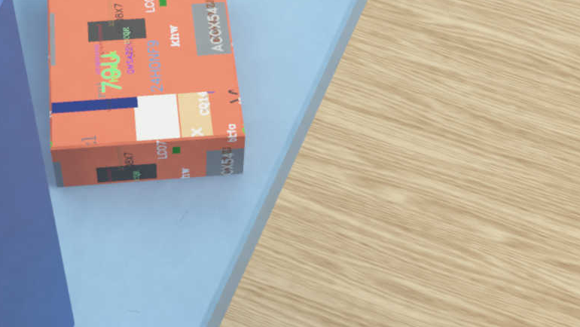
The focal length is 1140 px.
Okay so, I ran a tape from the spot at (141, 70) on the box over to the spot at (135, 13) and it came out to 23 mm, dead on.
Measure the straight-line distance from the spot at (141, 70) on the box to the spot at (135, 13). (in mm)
23 mm
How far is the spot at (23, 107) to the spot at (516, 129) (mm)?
963 mm
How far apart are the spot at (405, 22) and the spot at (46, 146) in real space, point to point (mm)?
899 mm
